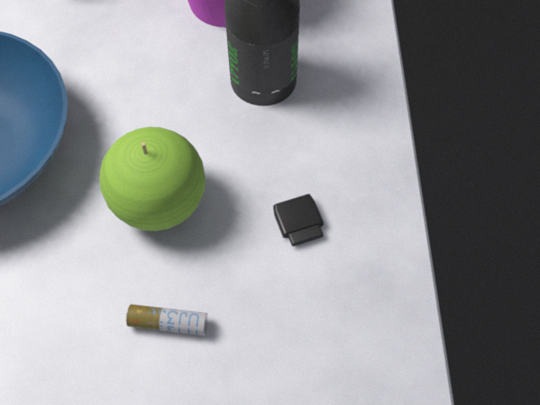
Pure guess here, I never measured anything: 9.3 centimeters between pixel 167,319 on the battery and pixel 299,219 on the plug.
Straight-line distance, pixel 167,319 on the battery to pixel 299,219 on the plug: 11.2 centimeters.
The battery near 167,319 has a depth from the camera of 45.7 centimeters.
